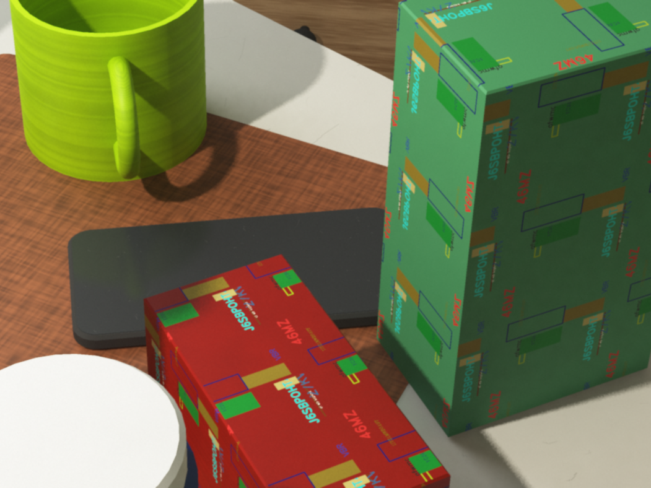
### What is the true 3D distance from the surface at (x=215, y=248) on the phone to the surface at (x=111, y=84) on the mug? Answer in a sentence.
In the real scene, the surface at (x=215, y=248) on the phone and the surface at (x=111, y=84) on the mug are separated by 0.087 m, point to point.

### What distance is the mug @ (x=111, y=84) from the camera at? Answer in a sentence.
The mug @ (x=111, y=84) has a depth from the camera of 0.735 m.

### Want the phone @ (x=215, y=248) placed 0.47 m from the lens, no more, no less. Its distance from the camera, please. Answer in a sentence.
In camera coordinates, the phone @ (x=215, y=248) has a depth of 0.745 m.

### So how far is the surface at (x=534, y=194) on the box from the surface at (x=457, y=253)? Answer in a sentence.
Measured point to point, the surface at (x=534, y=194) on the box and the surface at (x=457, y=253) are 0.037 m apart.

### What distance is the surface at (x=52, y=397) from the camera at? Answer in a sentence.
Along the camera's viewing axis, the surface at (x=52, y=397) is 0.482 m out.

